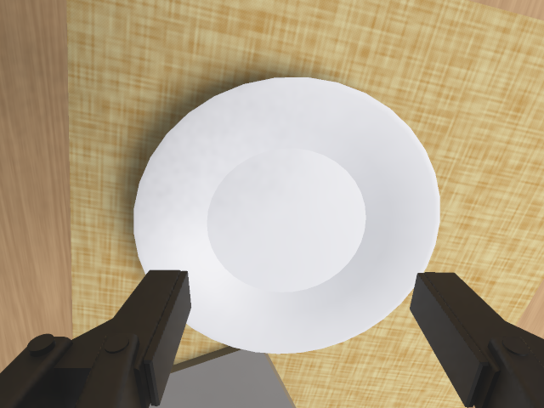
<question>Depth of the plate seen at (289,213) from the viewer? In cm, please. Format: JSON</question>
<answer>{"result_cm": 19.6}</answer>
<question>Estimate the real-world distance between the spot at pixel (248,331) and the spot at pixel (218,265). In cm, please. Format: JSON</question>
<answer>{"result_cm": 4.7}</answer>
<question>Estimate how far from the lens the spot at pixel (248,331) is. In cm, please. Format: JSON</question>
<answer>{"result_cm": 21.3}</answer>
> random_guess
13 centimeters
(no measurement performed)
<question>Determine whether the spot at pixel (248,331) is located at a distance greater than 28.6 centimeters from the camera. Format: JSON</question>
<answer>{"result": false}</answer>
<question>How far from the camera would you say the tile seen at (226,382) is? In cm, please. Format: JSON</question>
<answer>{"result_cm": 24.1}</answer>
